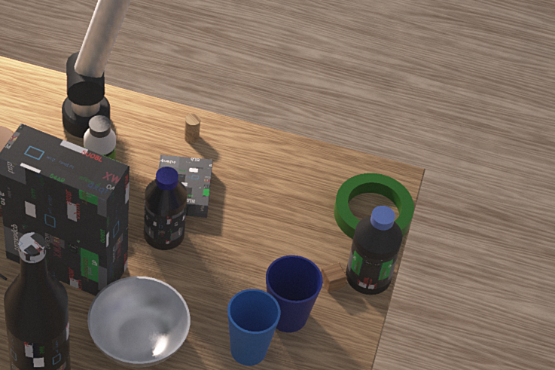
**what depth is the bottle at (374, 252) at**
Looks like 1.88 m.

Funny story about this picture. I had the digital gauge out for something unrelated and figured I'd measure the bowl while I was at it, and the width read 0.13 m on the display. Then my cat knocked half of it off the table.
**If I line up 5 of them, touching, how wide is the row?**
It works out to 0.65 m.

